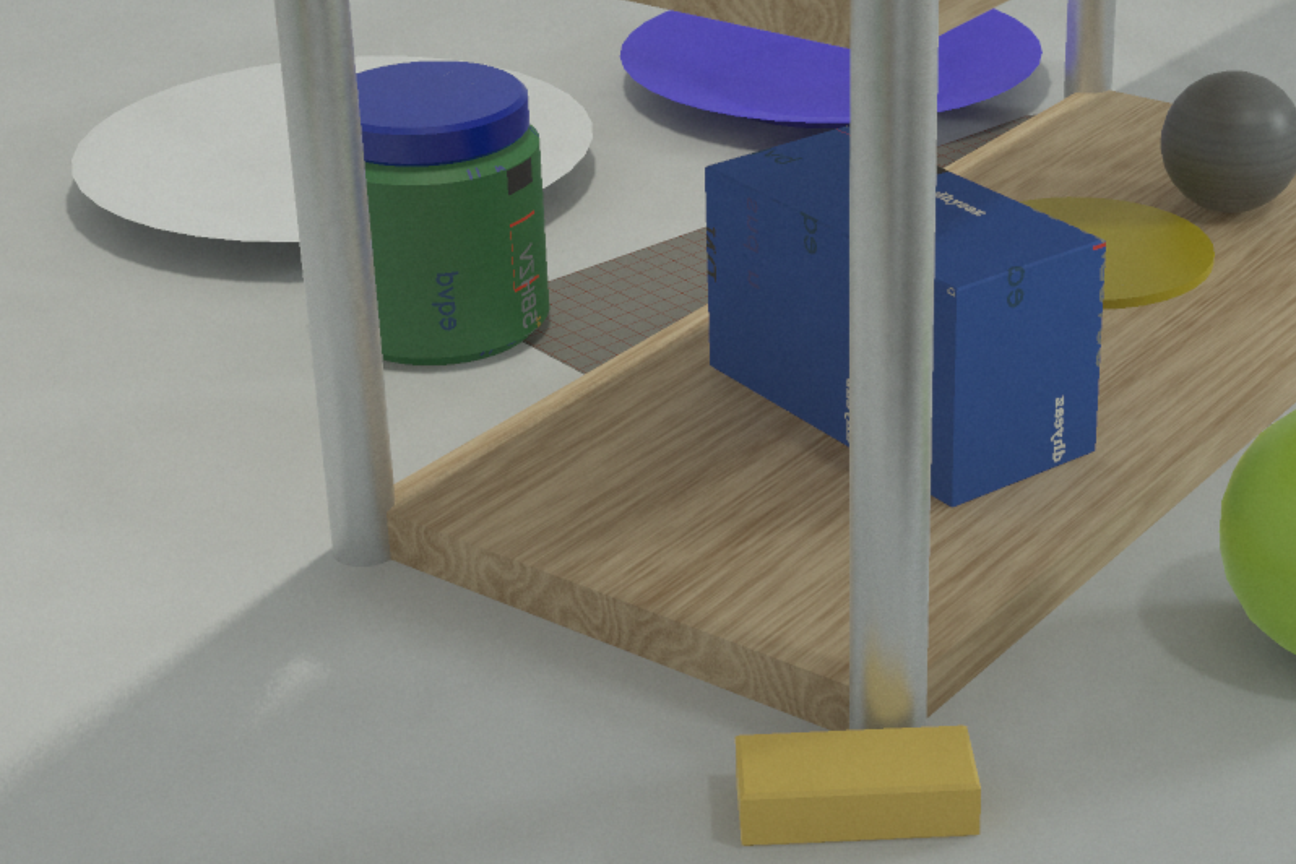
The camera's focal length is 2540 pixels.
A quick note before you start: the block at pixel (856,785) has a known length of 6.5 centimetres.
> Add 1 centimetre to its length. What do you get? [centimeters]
Going by the figure you gave, it's 7.5 centimetres.
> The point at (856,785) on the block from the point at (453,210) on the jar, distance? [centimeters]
I get 32.9 centimetres.
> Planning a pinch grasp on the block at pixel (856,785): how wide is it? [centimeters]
3.1 centimetres wide.
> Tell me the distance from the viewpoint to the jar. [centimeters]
Depth: 92.8 centimetres.
